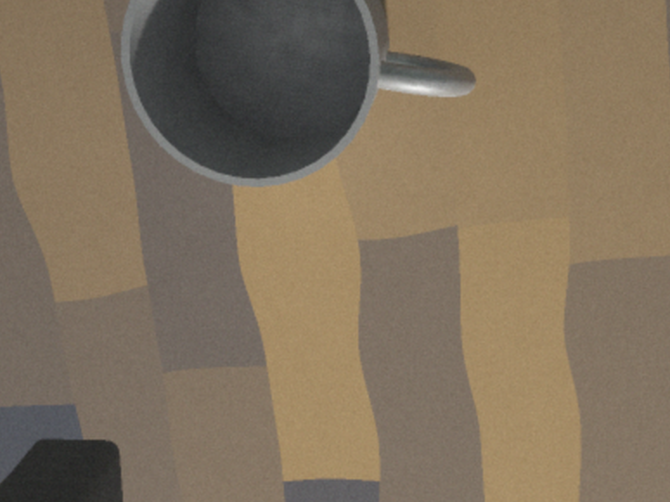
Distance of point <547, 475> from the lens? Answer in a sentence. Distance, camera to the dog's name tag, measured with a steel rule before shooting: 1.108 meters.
In camera coordinates, point <547, 475> has a depth of 0.452 meters.

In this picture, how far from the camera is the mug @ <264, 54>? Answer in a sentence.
The mug @ <264, 54> is at a depth of 0.402 meters.

